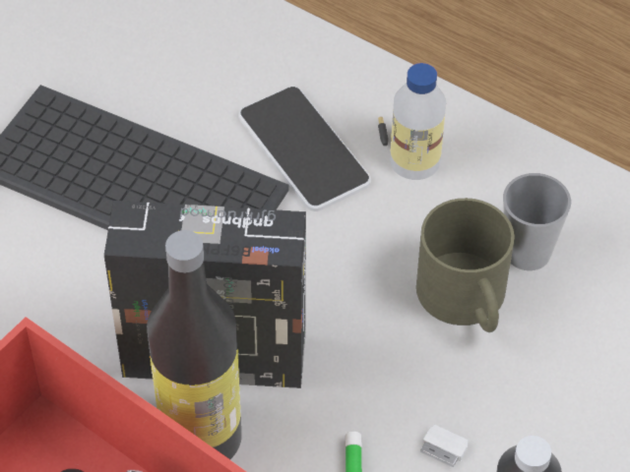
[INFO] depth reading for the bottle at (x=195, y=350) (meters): 1.49
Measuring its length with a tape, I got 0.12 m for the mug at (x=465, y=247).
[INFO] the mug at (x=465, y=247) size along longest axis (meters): 0.12
